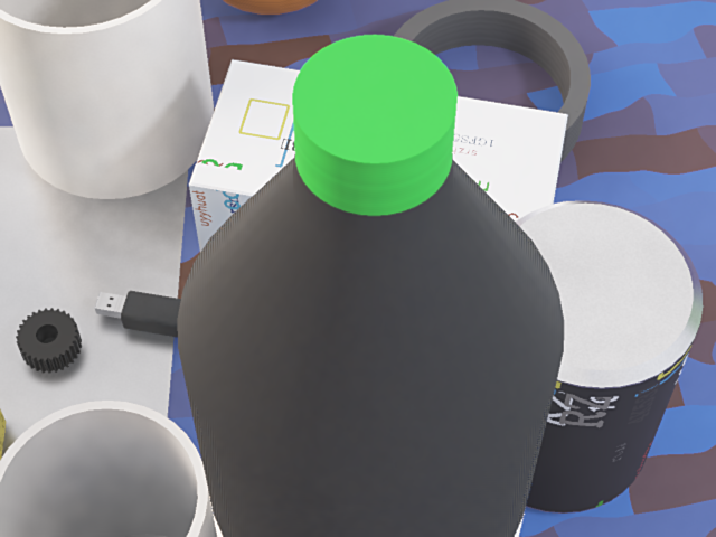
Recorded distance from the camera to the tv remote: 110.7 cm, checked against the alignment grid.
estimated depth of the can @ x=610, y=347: 45.8 cm
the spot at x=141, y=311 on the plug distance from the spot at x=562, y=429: 19 cm
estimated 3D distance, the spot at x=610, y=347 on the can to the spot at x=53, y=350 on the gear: 23.4 cm
